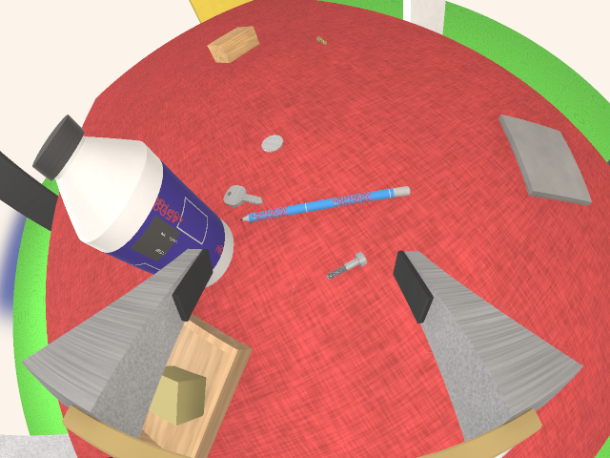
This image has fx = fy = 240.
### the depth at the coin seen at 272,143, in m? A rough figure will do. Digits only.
0.22

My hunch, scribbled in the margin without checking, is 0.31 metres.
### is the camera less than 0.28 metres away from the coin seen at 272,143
yes

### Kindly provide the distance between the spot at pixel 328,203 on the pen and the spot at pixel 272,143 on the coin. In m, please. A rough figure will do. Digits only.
0.09

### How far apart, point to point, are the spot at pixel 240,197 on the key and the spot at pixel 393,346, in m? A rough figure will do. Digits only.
0.17

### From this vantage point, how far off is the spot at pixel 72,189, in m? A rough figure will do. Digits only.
0.07

